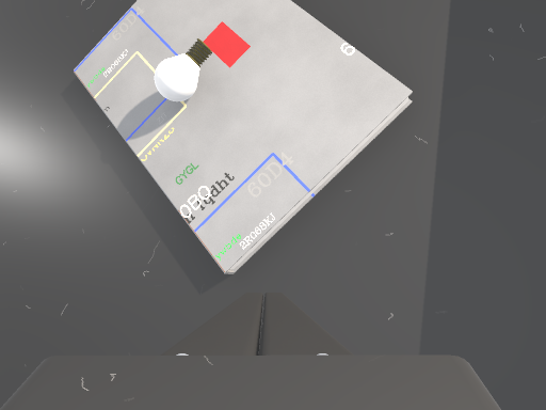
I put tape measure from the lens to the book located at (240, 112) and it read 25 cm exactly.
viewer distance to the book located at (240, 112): 25 cm
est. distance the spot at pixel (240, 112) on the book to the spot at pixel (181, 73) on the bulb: 5 cm
